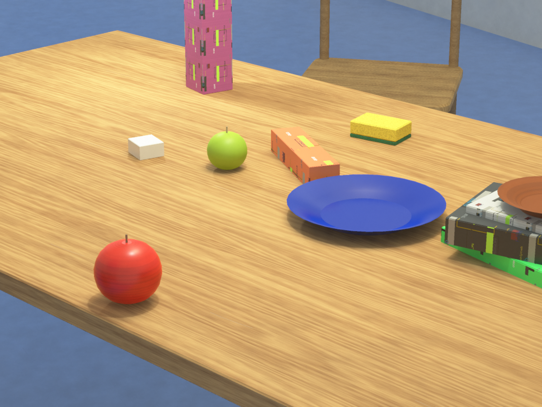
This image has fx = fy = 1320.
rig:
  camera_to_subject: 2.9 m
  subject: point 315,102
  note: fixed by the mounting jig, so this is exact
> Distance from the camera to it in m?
2.9 m
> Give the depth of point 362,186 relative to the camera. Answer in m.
2.4 m
